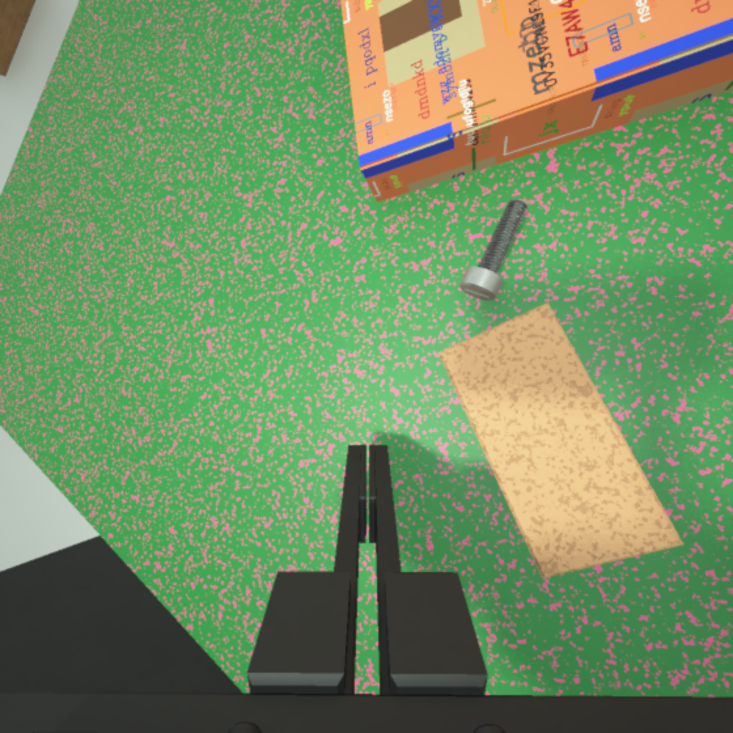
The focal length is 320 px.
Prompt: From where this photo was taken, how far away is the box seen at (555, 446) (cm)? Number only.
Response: 8.3

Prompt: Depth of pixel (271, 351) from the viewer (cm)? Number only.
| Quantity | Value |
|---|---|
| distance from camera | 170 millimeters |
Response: 17

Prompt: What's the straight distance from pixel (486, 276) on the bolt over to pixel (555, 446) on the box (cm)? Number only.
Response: 6.8

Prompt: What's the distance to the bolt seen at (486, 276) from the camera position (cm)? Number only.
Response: 12.4

